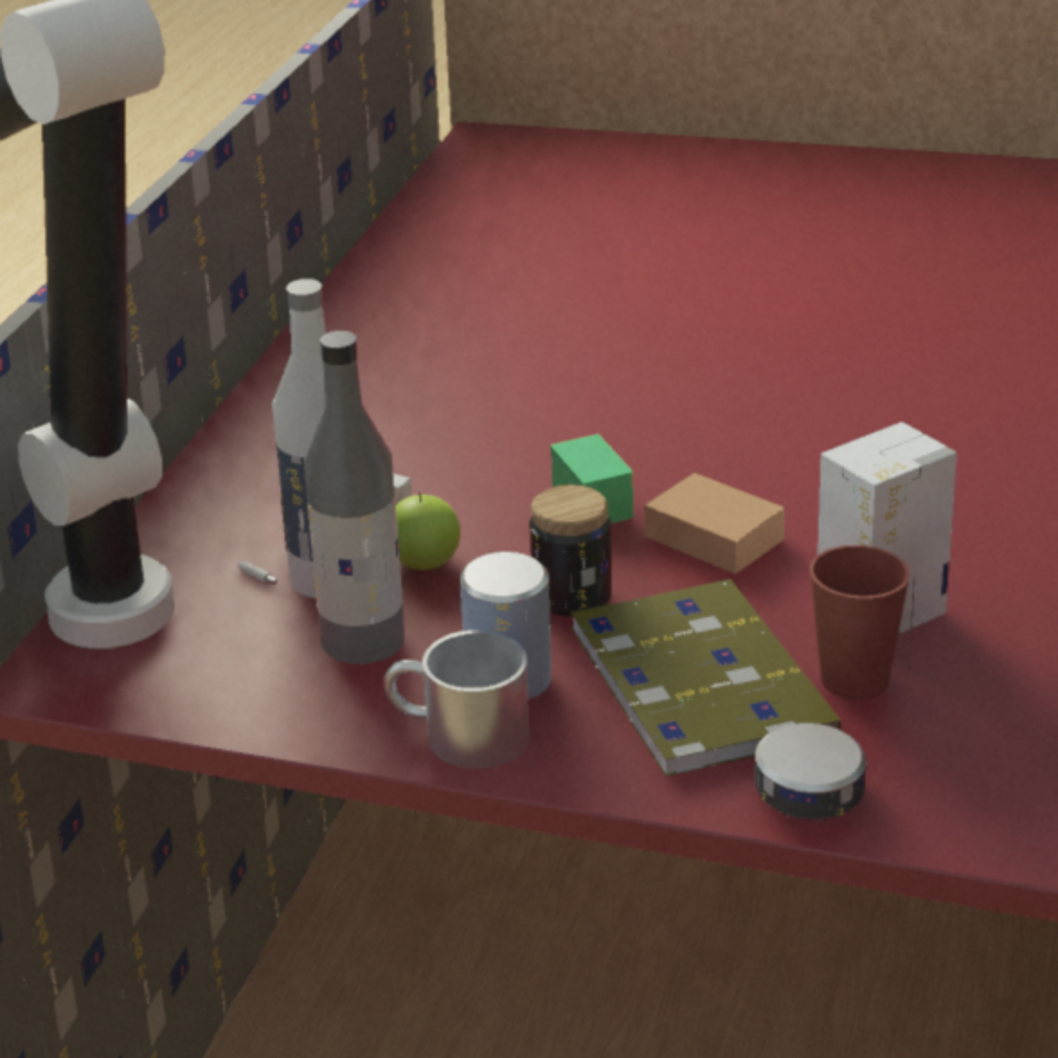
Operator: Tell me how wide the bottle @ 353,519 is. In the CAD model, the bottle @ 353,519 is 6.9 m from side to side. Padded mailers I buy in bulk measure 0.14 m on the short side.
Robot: Roughly 0.07 m. The 6.9 m figure must have the wrong number or unit.
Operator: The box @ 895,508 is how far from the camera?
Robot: 1.82 m.
